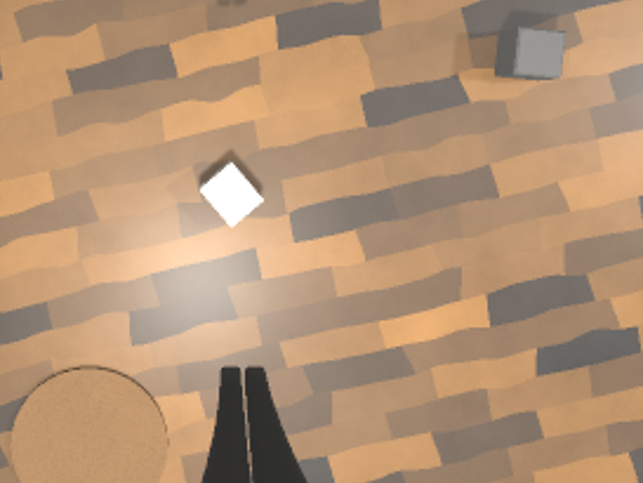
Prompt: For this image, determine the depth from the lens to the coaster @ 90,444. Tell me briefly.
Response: 401 millimeters from the camera.

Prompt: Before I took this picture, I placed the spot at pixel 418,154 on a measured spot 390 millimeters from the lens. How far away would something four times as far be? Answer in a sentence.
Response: Going by the figure you gave, it's 1560 millimeters.

